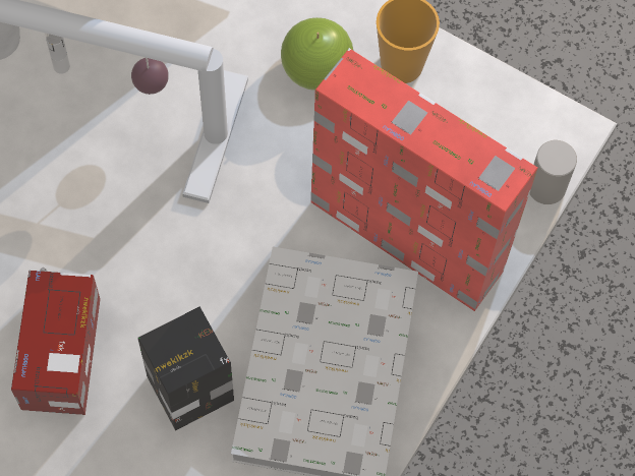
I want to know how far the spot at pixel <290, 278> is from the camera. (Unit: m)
1.79 m
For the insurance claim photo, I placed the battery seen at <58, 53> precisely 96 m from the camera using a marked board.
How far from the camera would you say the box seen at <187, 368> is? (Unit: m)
1.65 m
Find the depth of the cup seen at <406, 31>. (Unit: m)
1.9 m
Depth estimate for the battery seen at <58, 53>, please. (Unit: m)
That 96 m doesn't fit this picture. I'd estimate 1.78 m.
